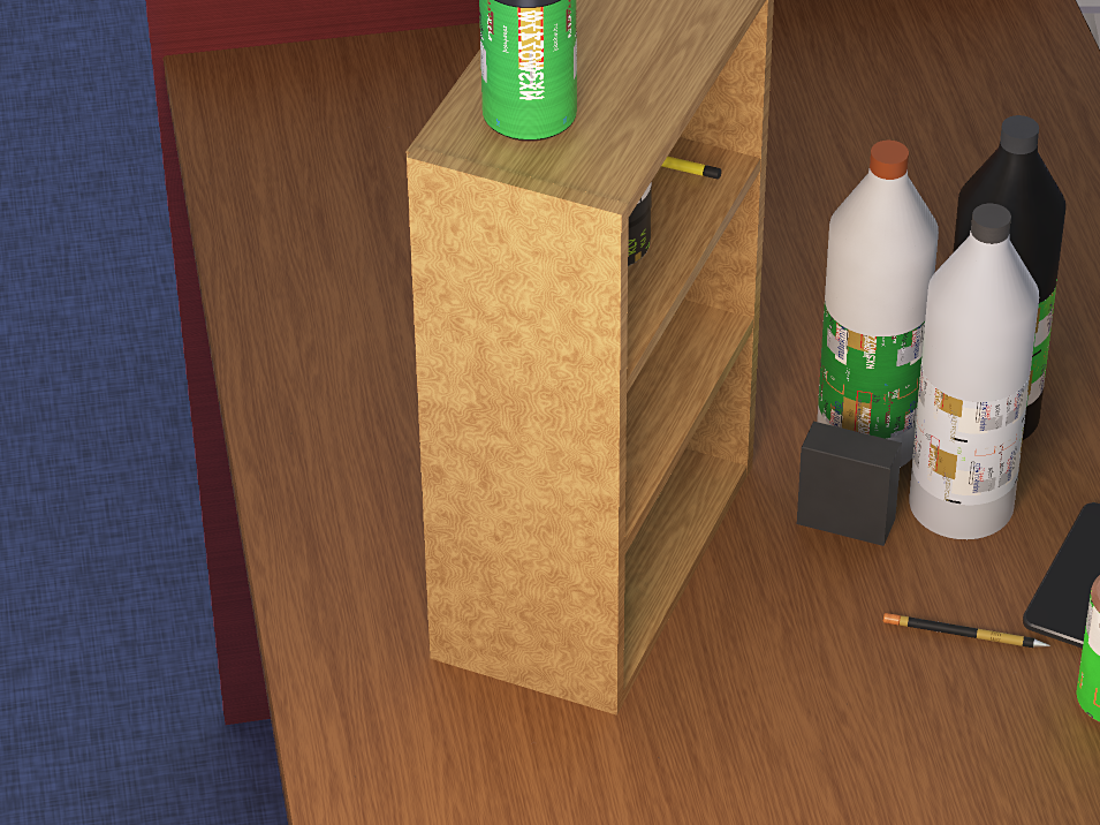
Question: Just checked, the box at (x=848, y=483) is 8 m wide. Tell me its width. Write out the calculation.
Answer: 8 m can't be right, so I'll go by the picture.
Distance ~ 279.6 cm
Edge pixels: (800, 471), (896, 495)
Apparent size = sqrt((896 - 800)**2 + (495 - 471)**2) = 99 px
Focal length ~ 3440 px
True size = distance * apparent size / focal length = 279.6 * 99 / 3440 = 8.0 cm
